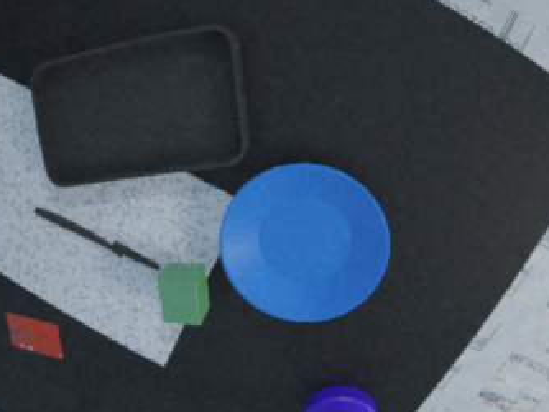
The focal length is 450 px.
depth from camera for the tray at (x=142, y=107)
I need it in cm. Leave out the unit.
41.7
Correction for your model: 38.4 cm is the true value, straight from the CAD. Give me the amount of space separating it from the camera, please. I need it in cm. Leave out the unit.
38.4
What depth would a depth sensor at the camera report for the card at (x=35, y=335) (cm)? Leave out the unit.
48.3
